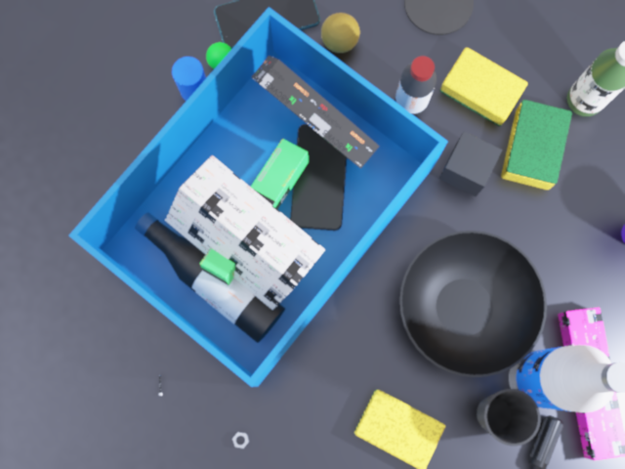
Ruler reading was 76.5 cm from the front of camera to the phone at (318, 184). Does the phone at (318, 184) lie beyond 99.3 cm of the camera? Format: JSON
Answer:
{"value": false}
